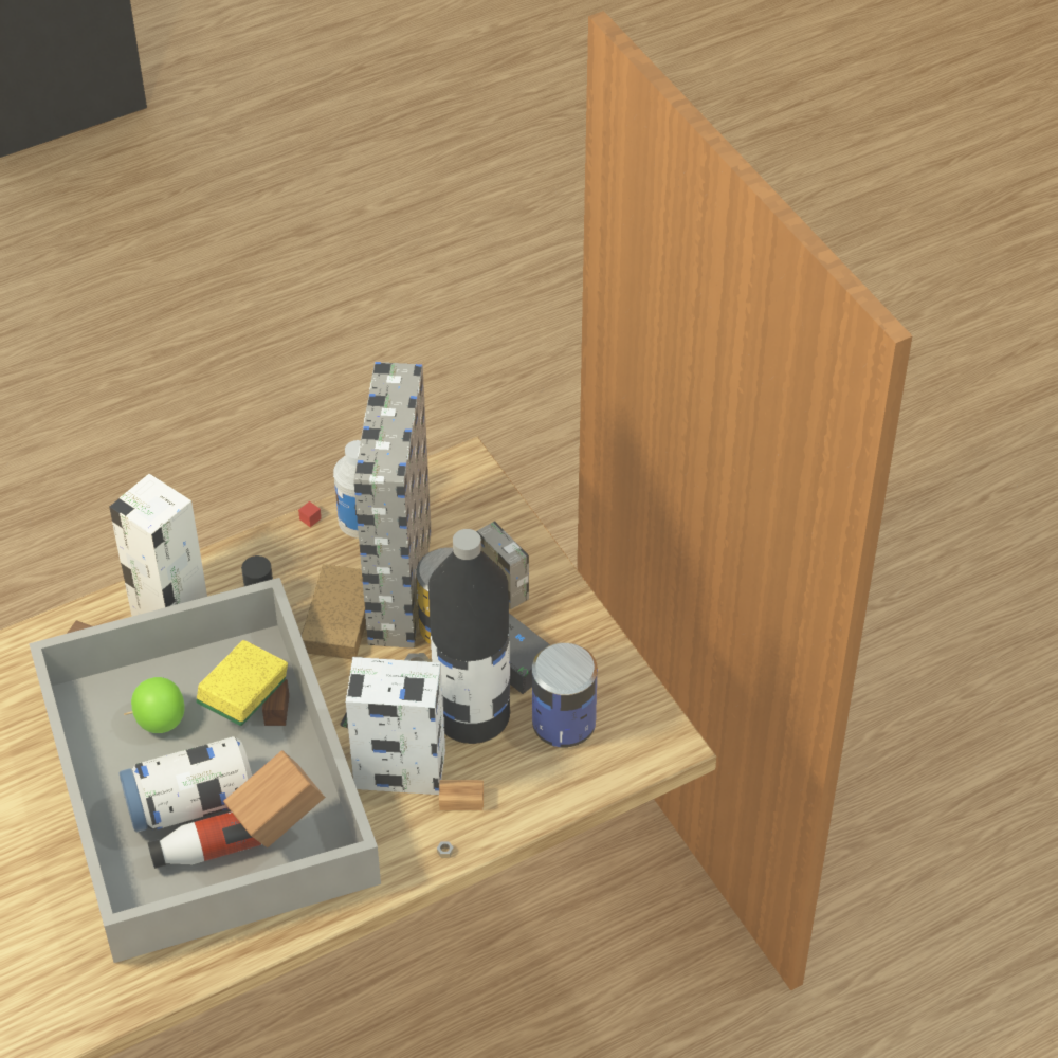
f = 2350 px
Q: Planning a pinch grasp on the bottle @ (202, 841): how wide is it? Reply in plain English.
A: Looks like 0.04 meters.
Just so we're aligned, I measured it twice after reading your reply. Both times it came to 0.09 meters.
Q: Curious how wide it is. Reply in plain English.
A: The stated value is 0.09 meters.
